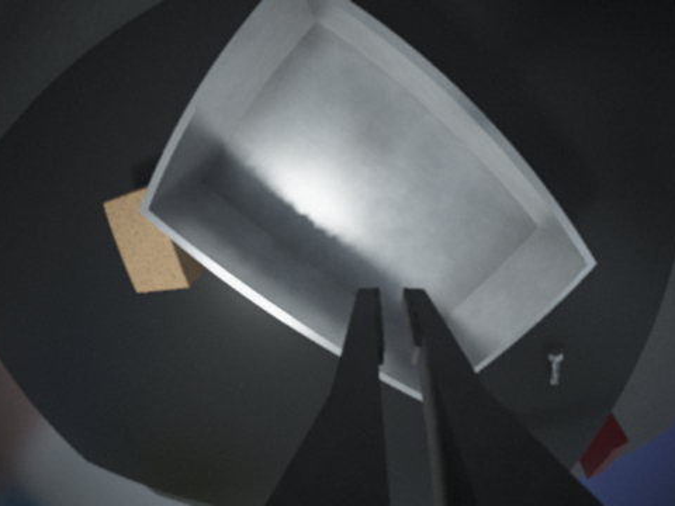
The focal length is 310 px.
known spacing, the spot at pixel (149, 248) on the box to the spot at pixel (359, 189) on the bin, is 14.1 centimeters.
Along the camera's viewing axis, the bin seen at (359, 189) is 18.3 centimeters out.
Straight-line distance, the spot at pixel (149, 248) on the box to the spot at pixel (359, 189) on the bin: 14.1 centimeters.
